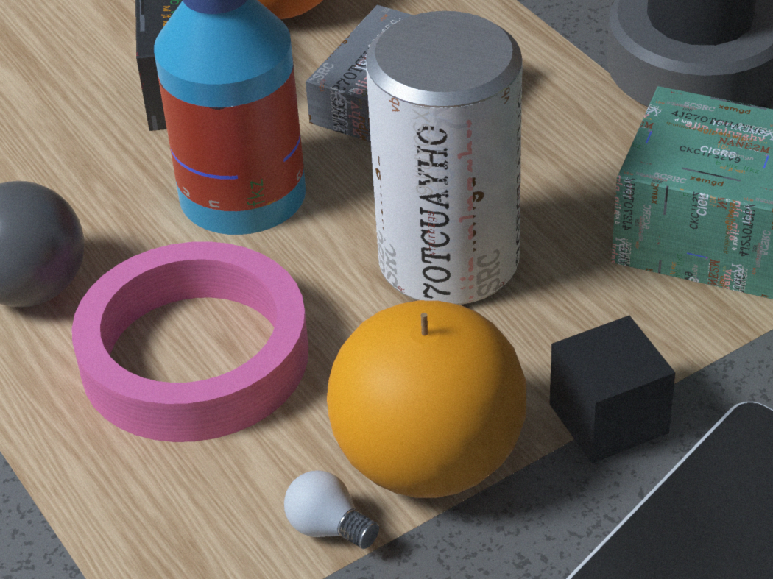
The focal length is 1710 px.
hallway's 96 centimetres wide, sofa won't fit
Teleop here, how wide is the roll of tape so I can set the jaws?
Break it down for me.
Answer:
Distance from the camera ≈ 73.3 cm
Endpoints: (76, 359), (305, 323)
Size in the image = √((305 - 76)² + (359 - 323)²) = 232 px
Physical size = distance from the camera × size in the image / focal length = 73.3 × 232 / 1710 = 9.9 cm
